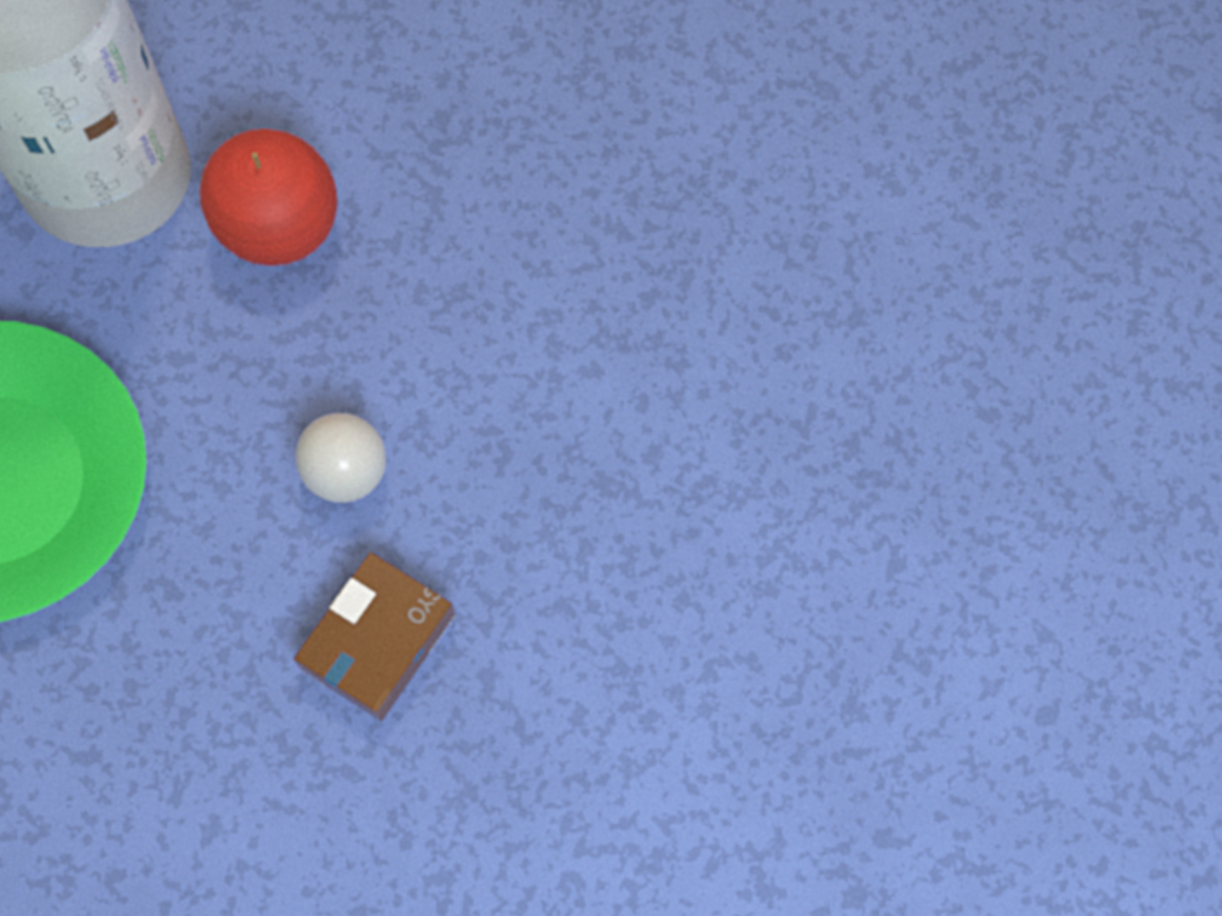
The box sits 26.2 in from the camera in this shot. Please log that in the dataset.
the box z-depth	26.2 in
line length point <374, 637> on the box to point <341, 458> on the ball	3 in
